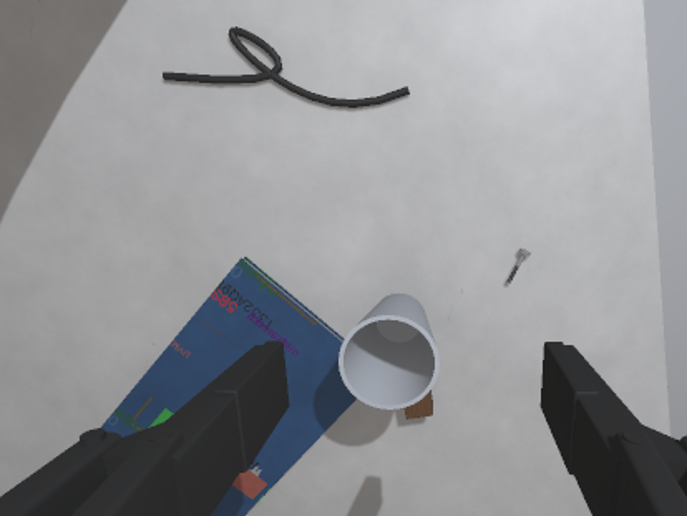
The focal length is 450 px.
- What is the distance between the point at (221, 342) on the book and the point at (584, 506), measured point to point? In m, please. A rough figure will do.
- 0.37 m
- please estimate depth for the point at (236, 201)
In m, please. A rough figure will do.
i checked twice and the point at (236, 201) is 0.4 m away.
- 0.4 m
